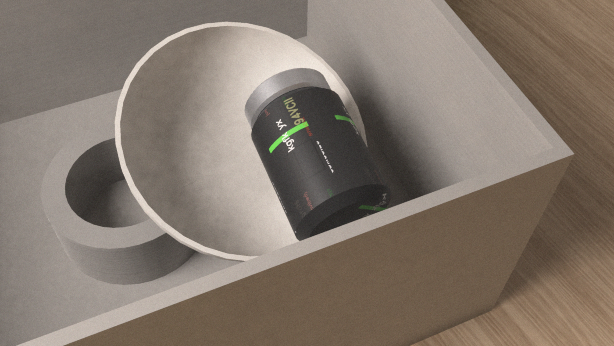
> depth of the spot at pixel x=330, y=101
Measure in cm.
It's roughly 40cm from the lens.
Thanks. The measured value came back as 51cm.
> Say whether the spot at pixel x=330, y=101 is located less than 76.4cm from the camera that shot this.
yep
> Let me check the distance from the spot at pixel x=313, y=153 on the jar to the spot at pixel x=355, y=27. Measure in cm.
It comes to 21.1cm.
